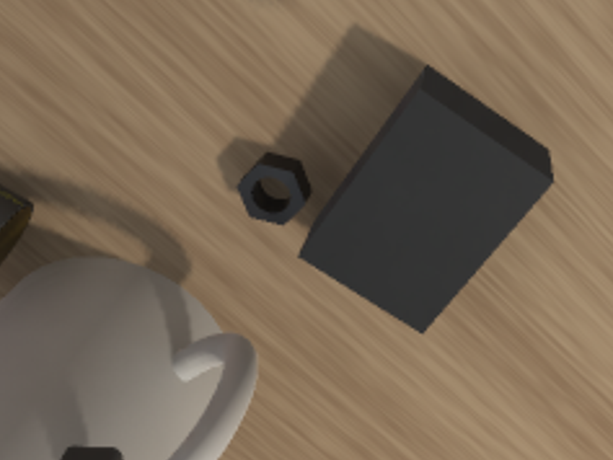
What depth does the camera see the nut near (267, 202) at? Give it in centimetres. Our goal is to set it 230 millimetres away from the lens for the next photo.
25.9 cm.

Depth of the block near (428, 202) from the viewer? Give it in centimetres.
22.4 cm.

